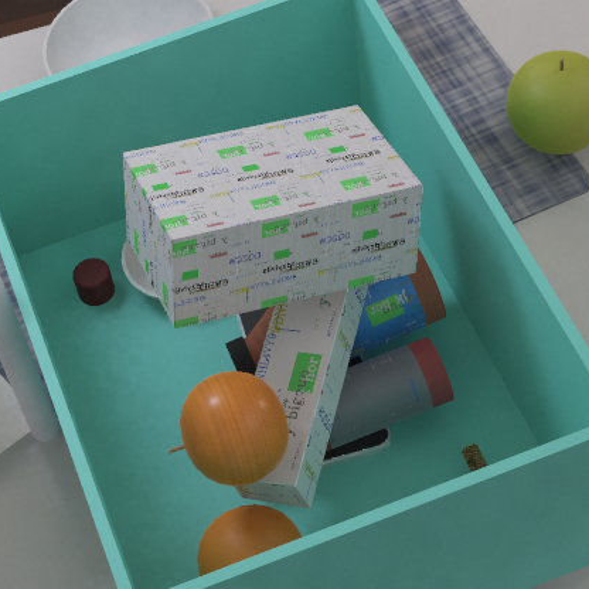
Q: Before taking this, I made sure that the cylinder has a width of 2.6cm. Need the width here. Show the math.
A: Physical size ≈ 2.6 cm (your figure)
Answer: 2.6 cm
